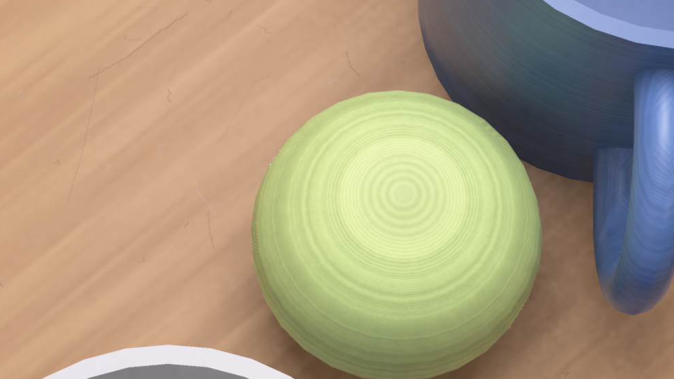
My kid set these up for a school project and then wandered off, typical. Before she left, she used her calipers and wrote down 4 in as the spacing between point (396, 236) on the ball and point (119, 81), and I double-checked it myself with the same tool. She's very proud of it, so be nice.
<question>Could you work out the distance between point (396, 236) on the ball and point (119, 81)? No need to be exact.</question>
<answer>4 in</answer>
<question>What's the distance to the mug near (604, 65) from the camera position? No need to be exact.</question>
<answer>13 in</answer>
